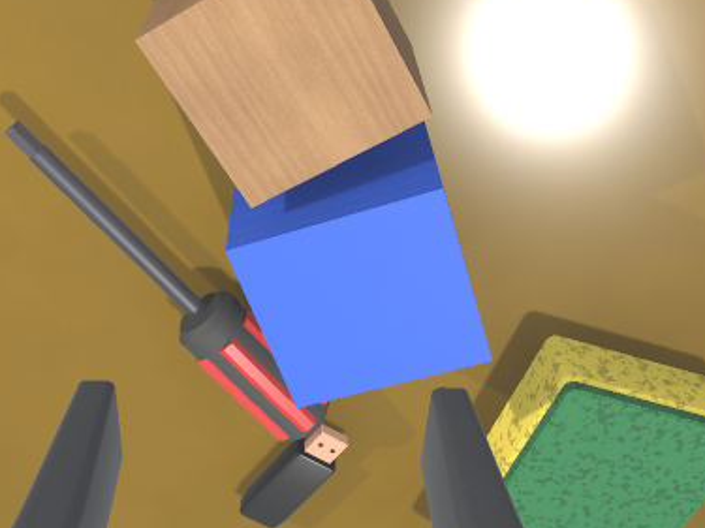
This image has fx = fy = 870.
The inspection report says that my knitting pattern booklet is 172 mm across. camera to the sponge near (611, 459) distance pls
The range from the camera to the sponge near (611, 459) is 298 mm.
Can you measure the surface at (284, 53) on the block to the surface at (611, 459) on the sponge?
The vector from the surface at (284, 53) on the block to the surface at (611, 459) on the sponge has a length of 184 mm.
